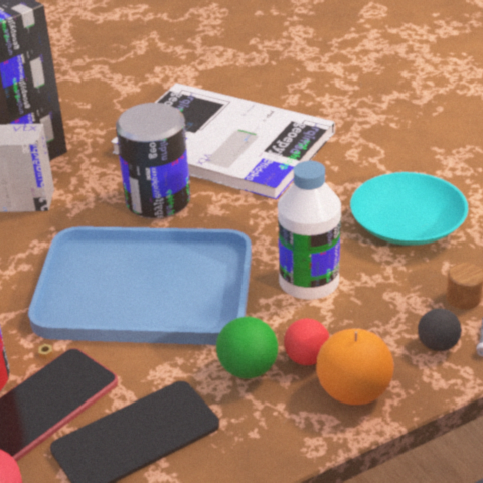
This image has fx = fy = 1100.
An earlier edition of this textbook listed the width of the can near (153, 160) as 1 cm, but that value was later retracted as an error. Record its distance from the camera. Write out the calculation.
Physical size ≈ 7.4 cm
Endpoints: (119, 163), (188, 158)
Size in pixels = √((188 - 119)² + (163 - 158)²) = 69 px
Depth = focal length × physical size / size in pixels = 1100 × 7.4 / 69 = 118.0 cm
